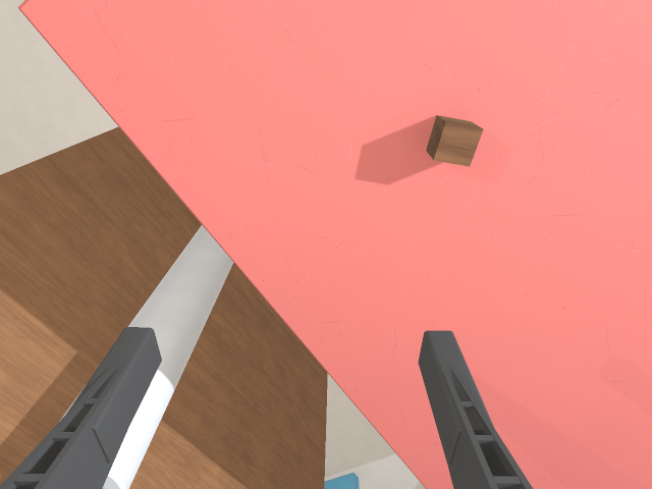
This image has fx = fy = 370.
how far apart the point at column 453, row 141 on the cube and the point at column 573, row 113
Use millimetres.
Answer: Around 69 mm
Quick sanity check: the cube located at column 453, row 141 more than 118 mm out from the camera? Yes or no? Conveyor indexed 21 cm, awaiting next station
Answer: Yes
